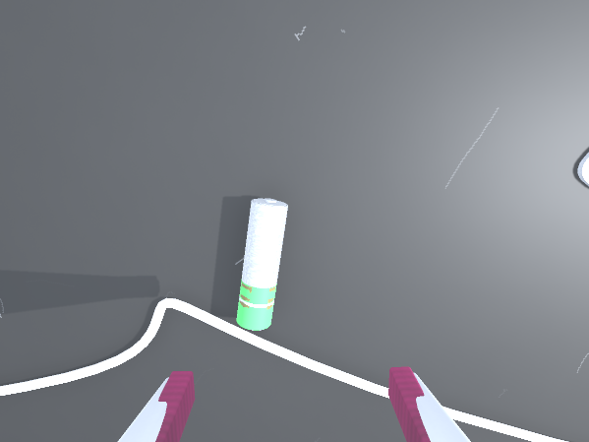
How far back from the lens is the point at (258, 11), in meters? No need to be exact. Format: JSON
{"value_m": 0.17}
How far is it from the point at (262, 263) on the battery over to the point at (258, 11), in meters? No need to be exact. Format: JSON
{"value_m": 0.12}
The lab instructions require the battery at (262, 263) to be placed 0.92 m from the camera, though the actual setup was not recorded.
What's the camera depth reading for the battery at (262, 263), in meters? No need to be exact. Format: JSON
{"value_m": 0.18}
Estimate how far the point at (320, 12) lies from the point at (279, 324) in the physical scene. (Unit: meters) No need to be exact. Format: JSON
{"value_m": 0.16}
